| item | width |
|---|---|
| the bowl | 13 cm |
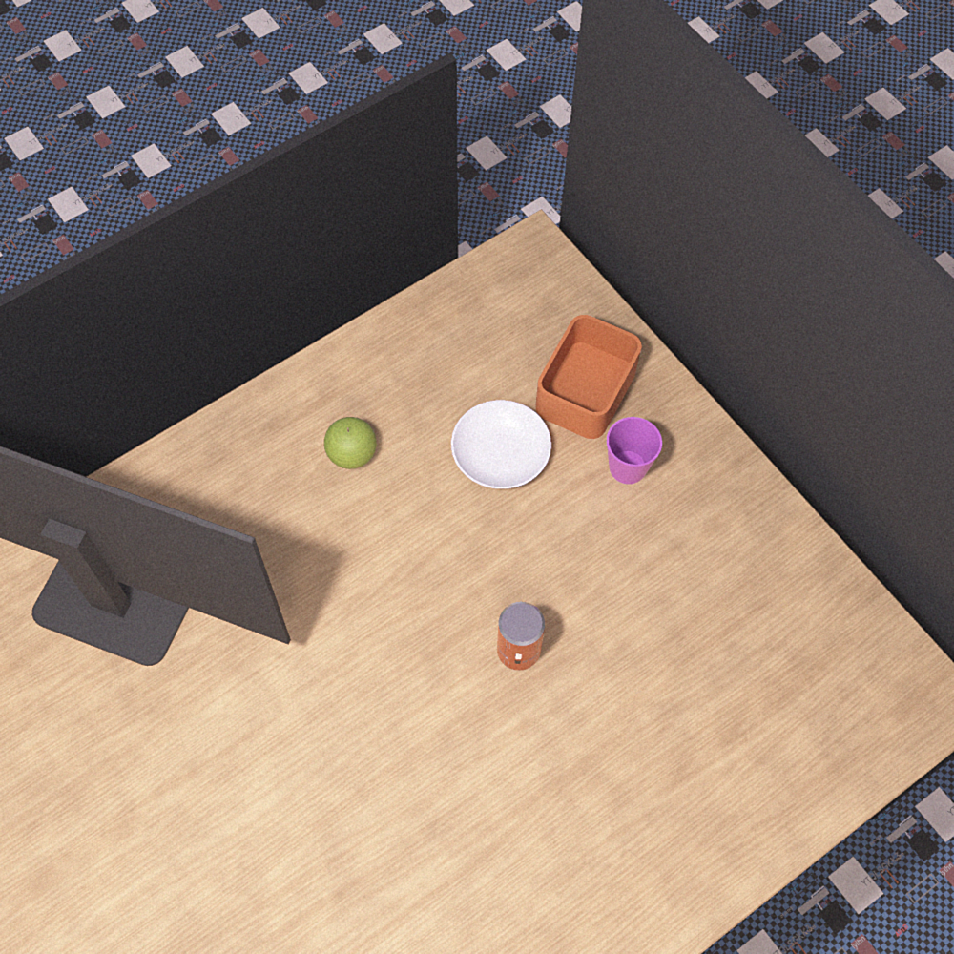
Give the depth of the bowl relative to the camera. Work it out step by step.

True size ~ 13.0 cm (as stated)
Opposite edges: (451, 444), (549, 444)
Apparent size = 549 - 451 = 98 px
Focal length ~ 1340 px
Depth = focal length * true size / apparent size = 1340 * 13.0 / 98 = 177.8 cm
